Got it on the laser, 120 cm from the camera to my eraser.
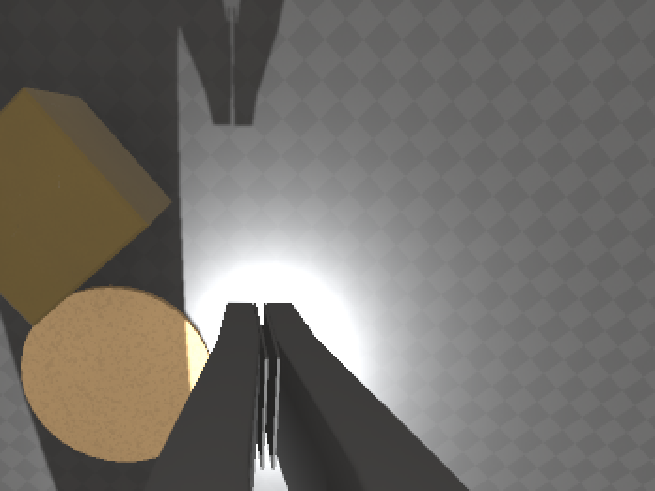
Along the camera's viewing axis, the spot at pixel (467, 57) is 21 cm out.
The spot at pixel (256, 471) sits 25 cm from the camera.
